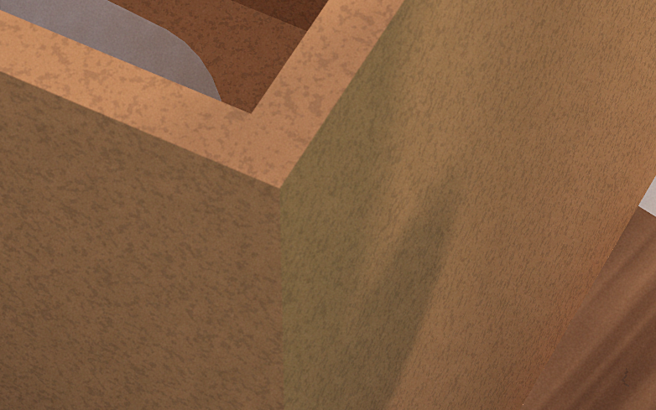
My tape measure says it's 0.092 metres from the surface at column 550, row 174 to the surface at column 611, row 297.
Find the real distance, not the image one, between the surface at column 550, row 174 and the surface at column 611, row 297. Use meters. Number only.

0.092

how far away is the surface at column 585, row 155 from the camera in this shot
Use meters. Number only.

0.755

